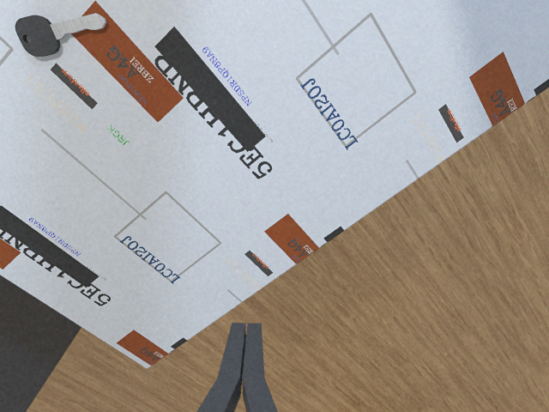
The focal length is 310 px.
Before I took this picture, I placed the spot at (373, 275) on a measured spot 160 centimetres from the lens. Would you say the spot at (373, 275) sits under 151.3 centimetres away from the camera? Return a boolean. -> false
